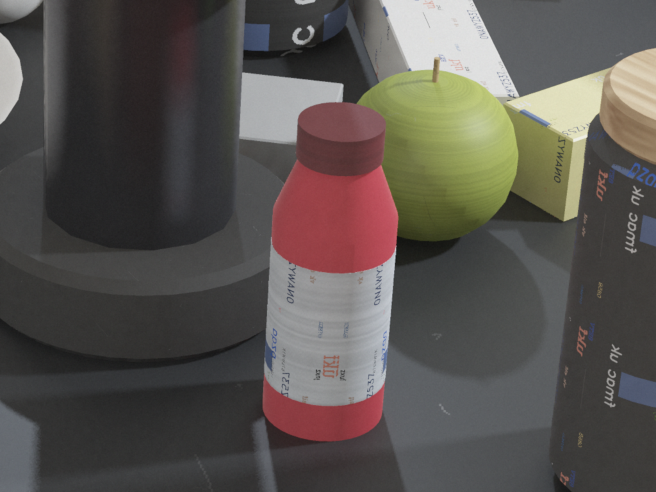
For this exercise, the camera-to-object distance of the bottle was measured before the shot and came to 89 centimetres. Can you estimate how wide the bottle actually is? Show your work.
Depth = 89.0 cm (given)
Edges: (270, 267), (392, 276)
Size in the image = √((392 - 270)² + (276 - 267)²) = 122 px
Focal length ≈ 2480 px
Actual size = depth × size in the image / focal length = 89.0 × 122 / 2480 = 4.4 cm
